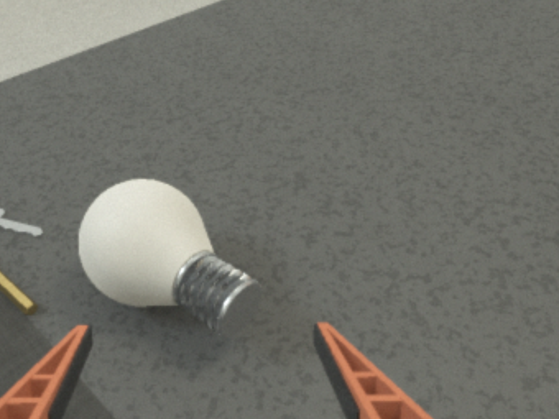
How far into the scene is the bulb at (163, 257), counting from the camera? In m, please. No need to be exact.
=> I'd estimate 0.19 m.
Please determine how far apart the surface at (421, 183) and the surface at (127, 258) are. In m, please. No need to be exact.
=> approx 0.18 m
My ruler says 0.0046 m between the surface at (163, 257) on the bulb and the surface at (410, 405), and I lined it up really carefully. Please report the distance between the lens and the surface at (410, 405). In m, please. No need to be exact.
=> It's 0.09 m away.
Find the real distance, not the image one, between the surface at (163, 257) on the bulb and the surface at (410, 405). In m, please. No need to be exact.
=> Roughly 0.13 m. The 0.0046 m figure must have the wrong number or unit.
